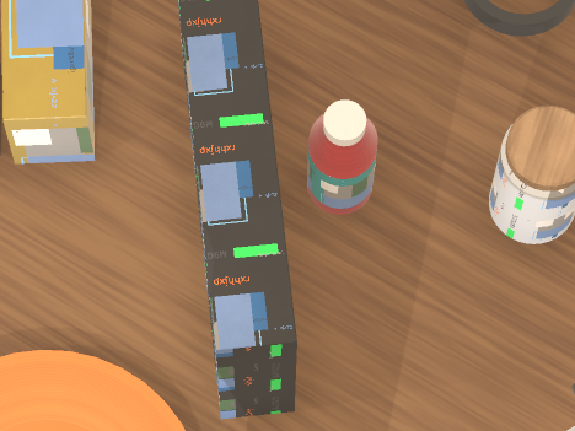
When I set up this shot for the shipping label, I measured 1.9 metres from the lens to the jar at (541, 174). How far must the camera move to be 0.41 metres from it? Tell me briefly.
That comes to 1.49 metres.

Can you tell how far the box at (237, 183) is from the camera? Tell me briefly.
The camera is 1.83 metres from the box at (237, 183).

